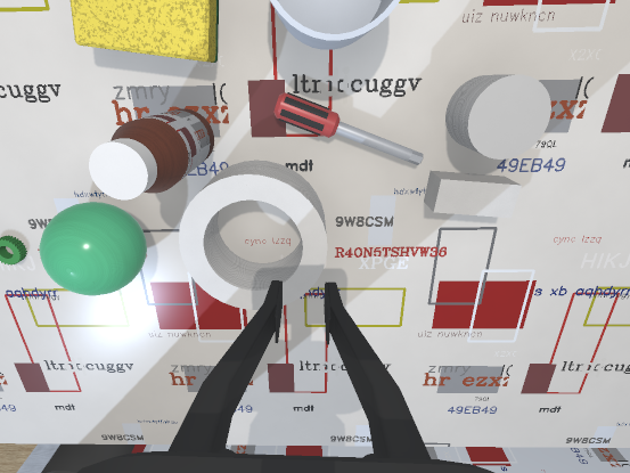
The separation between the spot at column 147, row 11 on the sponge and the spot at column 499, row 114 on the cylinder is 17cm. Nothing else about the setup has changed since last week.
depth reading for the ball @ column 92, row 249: 19cm
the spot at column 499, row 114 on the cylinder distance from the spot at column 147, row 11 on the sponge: 17cm
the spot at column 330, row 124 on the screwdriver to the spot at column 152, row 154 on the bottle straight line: 9cm
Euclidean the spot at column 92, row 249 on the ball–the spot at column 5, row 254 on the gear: 10cm
